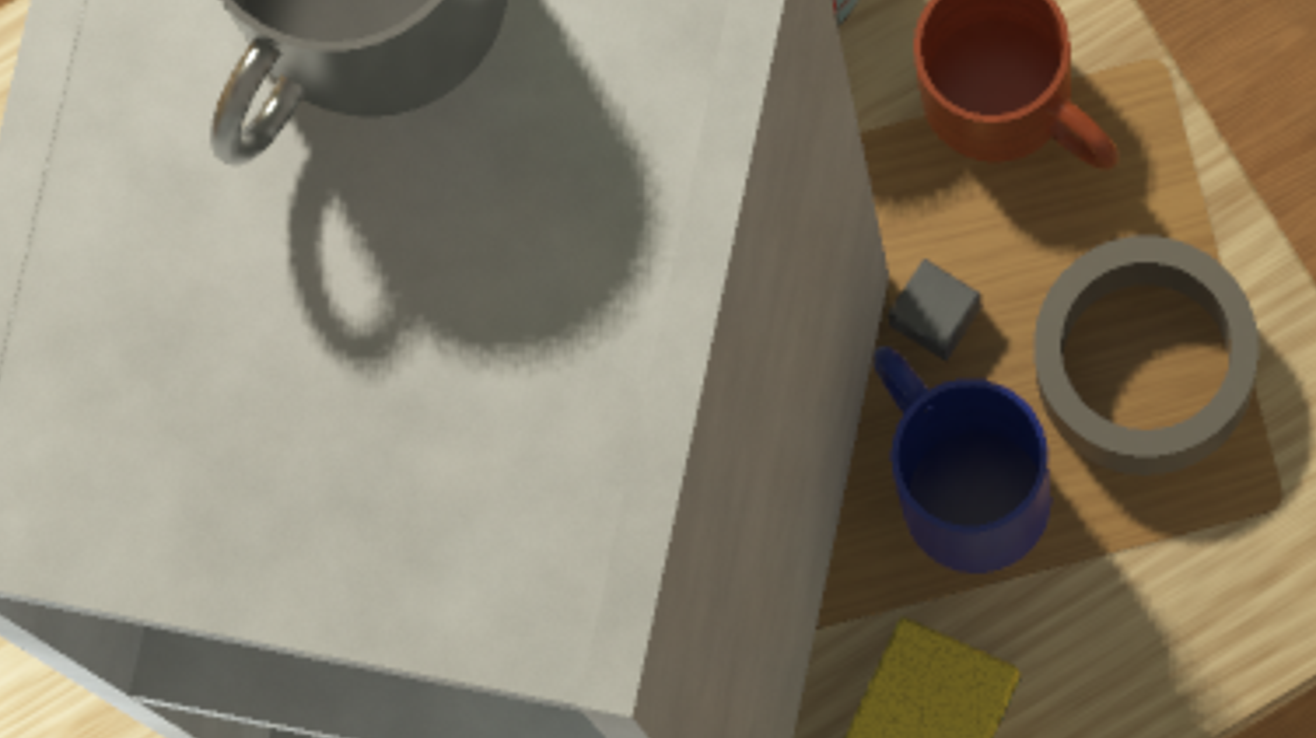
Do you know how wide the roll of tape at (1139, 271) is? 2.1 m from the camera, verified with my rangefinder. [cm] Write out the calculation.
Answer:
Distance from the camera ~ 210.0 cm (as stated)
Edge pixels: (1034, 339), (1256, 371)
Apparent size = sqrt((1256 - 1034)**2 + (371 - 339)**2) = 224 px
Focal length ~ 4830 px
Real size = distance from the camera * apparent size / focal length = 210.0 * 224 / 4830 = 9.7 cm
